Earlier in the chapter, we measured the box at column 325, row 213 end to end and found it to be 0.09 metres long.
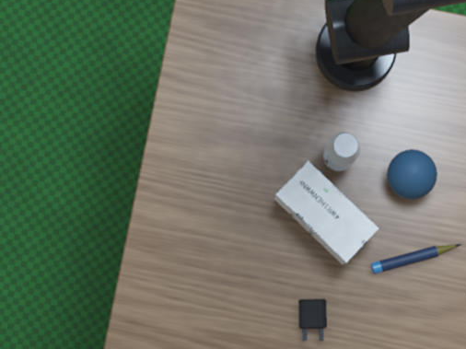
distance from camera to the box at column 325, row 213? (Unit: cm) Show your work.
Actual size = 9.0 cm (your figure)
Edges: (291, 180), (360, 246)
Apparent size = √((360 − 291)² + (246 − 180)²) = 95 px
Focal length ≈ 1340 px
Distance from the camera = focal length × actual size / apparent size = 1340 × 9.0 / 95 = 126.9 cm
